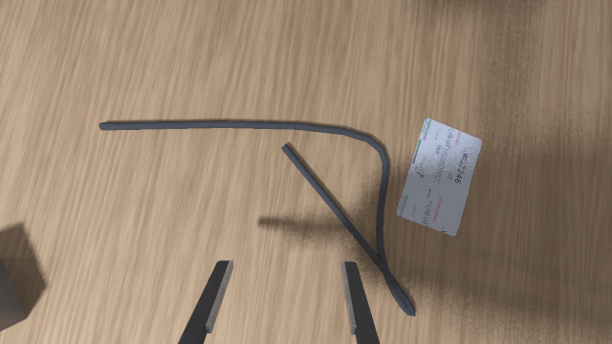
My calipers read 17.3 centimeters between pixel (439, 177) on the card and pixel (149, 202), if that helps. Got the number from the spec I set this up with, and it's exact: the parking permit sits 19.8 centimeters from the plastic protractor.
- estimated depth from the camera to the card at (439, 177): 16.1 centimeters.
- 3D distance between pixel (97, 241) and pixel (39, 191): 4 centimeters.
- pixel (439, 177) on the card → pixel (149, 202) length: 17.3 centimeters.
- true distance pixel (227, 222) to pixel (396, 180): 10.5 centimeters.
